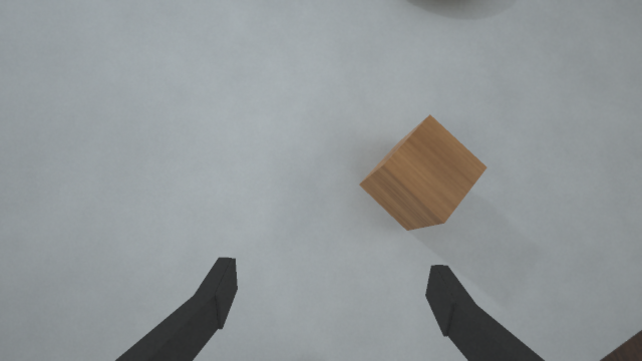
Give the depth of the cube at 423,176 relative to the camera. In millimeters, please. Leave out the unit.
196

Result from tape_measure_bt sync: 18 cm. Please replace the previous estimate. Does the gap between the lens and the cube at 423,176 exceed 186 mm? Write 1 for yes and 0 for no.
0

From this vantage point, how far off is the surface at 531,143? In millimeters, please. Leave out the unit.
260

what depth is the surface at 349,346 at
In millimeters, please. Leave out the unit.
195

